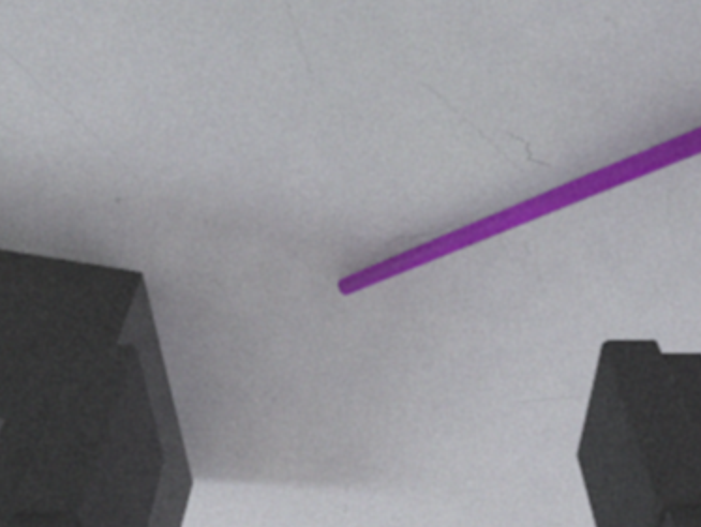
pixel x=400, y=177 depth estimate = 126 mm
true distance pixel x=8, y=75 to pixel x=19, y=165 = 23 mm
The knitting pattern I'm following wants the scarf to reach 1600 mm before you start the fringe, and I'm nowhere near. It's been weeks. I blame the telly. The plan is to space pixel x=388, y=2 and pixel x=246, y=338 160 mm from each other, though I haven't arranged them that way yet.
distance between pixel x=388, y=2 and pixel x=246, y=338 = 100 mm
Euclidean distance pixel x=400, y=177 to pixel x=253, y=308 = 56 mm
